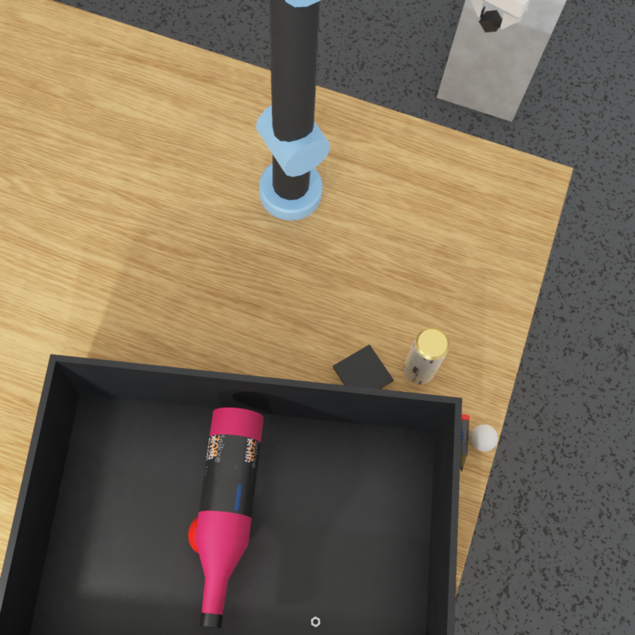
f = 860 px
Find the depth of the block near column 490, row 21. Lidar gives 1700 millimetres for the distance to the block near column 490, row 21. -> 1700 millimetres
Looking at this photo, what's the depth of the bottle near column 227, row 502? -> 1468 millimetres
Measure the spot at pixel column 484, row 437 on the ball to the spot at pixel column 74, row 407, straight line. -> 793 millimetres
